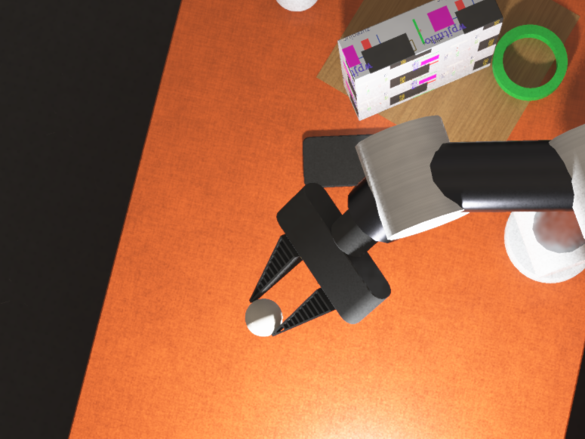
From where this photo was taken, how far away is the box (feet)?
approximately 6.7 ft
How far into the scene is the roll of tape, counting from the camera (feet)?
approximately 7.6 ft
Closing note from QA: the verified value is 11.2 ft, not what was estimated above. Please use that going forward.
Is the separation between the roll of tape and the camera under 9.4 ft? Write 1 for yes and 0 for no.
0
